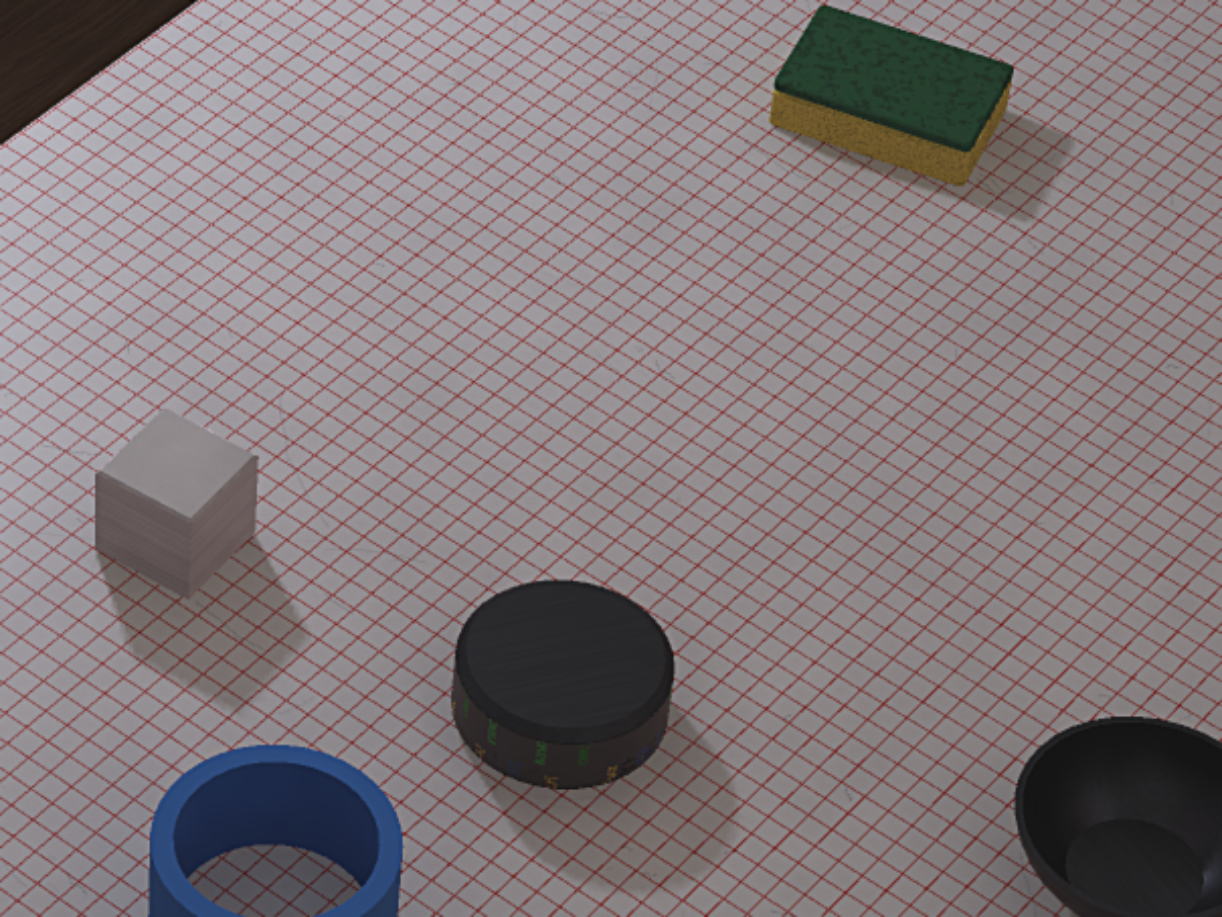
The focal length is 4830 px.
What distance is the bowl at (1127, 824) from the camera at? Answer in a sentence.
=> It's roughly 6.1 ft from the lens.
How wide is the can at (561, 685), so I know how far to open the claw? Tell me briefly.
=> roughly 0.3 ft
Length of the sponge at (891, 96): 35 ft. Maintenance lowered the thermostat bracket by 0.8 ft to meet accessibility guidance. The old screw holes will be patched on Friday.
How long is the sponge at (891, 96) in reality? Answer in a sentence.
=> I think there's been a mix-up: it looks like 0.3 ft, not 35 ft.
